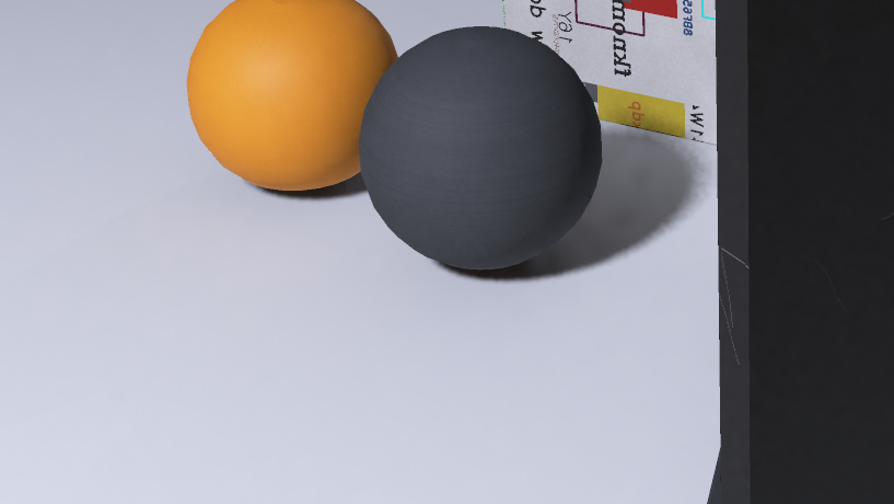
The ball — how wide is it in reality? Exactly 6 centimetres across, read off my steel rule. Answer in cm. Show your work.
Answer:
True span ≈ 6.0 cm (your figure)
Answer: 6.0 cm
